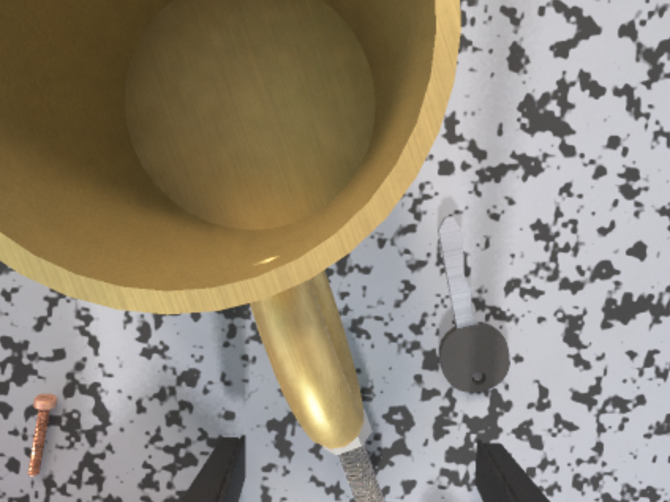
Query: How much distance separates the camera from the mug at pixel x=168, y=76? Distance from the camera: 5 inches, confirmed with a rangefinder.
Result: 5 inches.
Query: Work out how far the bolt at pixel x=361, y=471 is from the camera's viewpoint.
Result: 5 inches.
